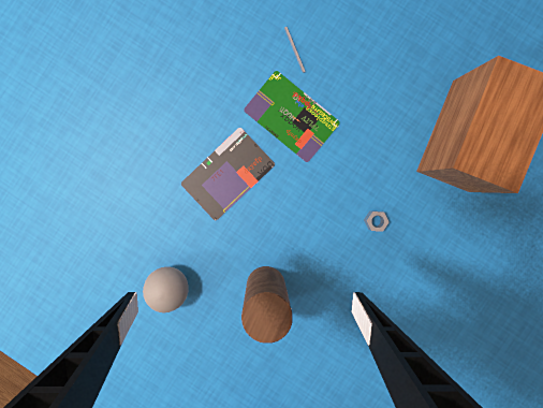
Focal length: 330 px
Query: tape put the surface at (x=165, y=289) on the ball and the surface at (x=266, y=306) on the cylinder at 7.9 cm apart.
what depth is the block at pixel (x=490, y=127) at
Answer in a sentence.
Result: The range from the camera to the block at pixel (x=490, y=127) is 21.8 cm.
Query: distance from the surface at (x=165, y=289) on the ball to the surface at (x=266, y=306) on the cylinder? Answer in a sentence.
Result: A string stretched from the surface at (x=165, y=289) on the ball to the surface at (x=266, y=306) on the cylinder would measure 7.9 cm.
